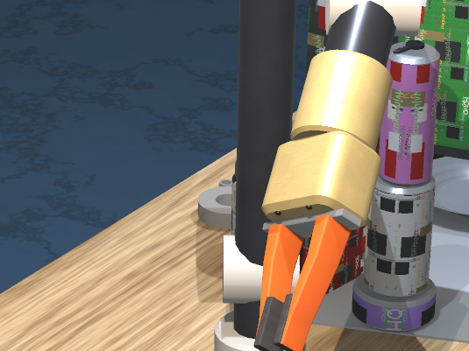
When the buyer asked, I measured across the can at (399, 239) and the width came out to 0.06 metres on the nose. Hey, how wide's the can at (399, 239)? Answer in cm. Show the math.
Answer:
Actual size ~ 6.0 cm (as stated)
No estimate is needed, so the answer is 6.0 cm.
